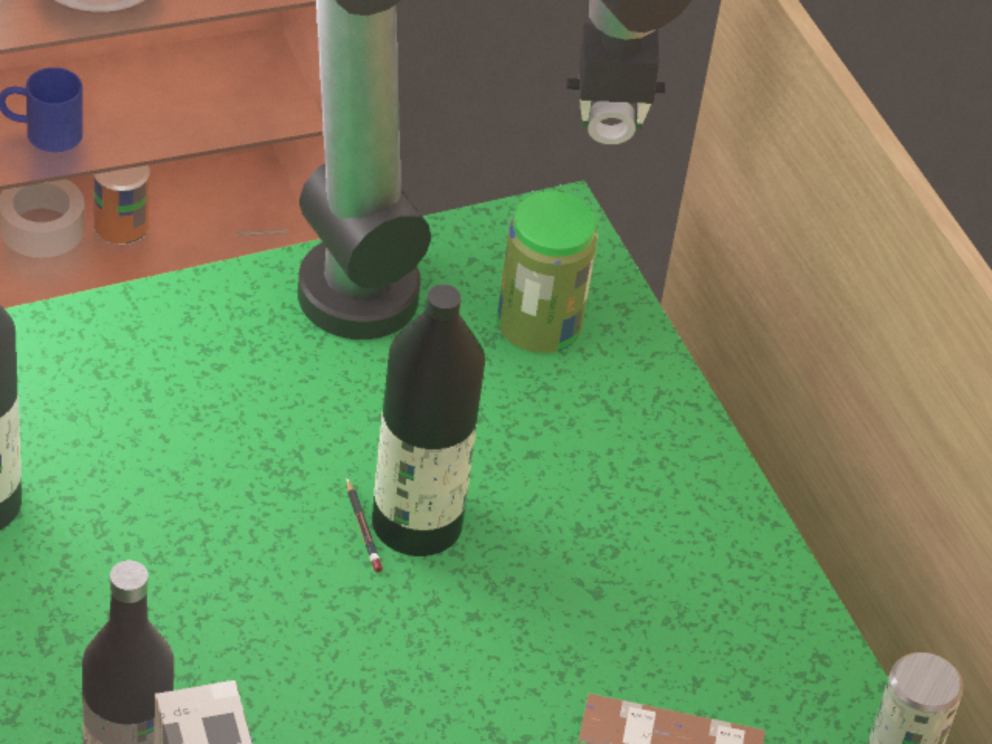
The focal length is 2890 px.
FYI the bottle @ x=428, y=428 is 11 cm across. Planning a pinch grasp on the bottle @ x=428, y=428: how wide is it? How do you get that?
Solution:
True size: about 11.0 cm, as given
Answer: 11.0 cm
